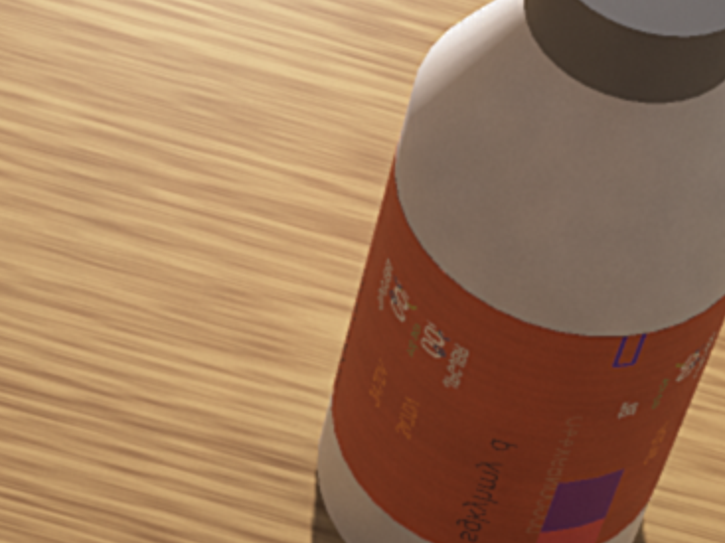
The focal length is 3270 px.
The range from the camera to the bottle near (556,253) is 17 inches.
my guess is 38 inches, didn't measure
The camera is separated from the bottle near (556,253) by 17 inches.
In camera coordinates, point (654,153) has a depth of 16.8 inches.
